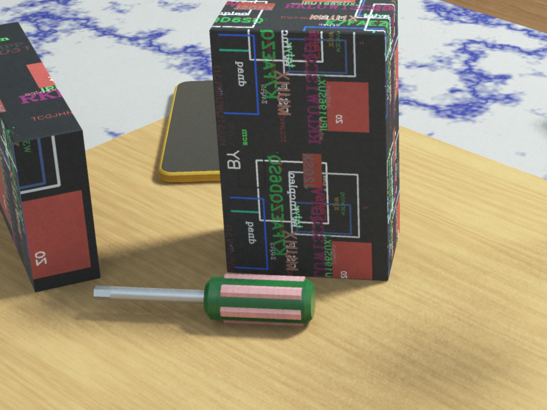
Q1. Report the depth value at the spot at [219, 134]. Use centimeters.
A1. The camera is 82.1cm from the spot at [219, 134].

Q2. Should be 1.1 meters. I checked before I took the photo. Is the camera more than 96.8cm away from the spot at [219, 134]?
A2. Yes.

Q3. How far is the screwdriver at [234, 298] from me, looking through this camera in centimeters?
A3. That's 107.2cm.

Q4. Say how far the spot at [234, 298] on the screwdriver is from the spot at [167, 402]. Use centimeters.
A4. It comes to 10.3cm.

